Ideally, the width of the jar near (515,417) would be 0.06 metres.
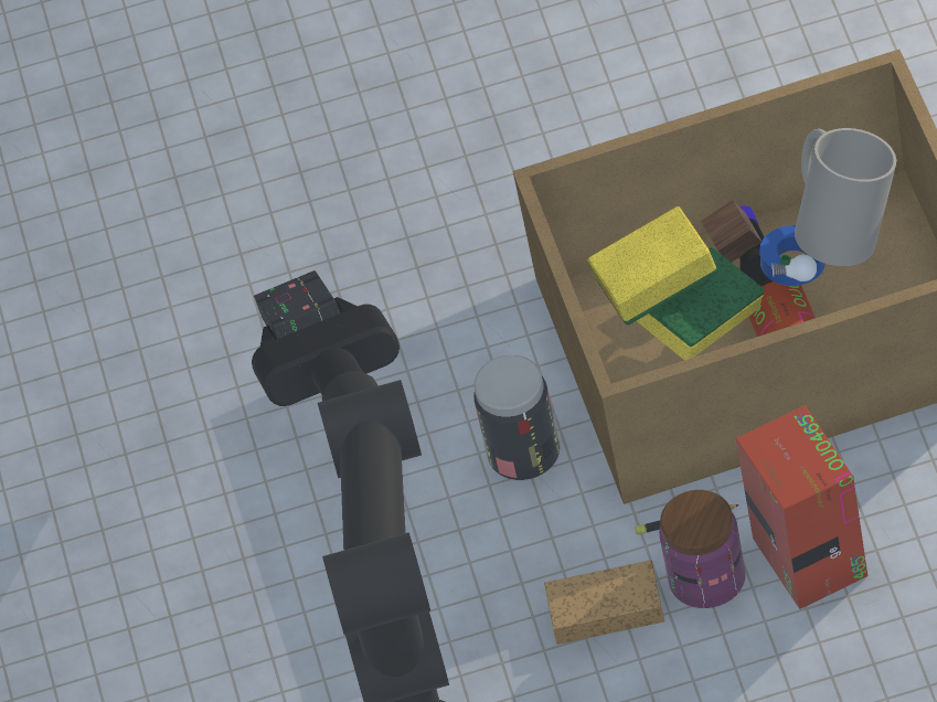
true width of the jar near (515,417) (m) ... 0.07
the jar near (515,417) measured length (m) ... 0.13
